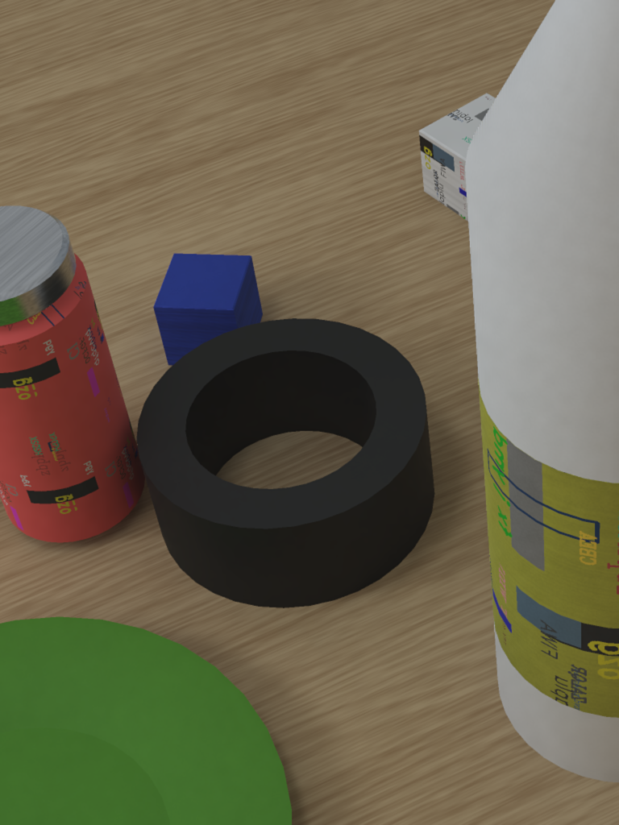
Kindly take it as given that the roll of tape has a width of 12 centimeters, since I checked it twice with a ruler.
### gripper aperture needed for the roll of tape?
The stated value is 12 centimeters.

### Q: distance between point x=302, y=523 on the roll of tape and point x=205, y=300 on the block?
16.3 centimeters

